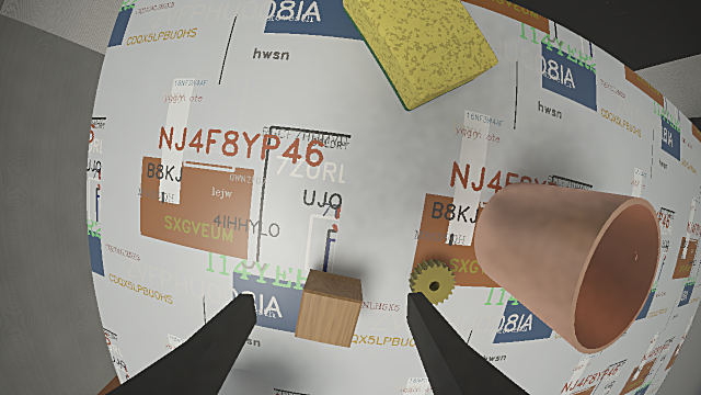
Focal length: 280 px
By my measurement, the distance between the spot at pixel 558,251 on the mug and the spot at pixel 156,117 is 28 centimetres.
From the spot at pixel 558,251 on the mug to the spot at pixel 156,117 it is 28 centimetres.
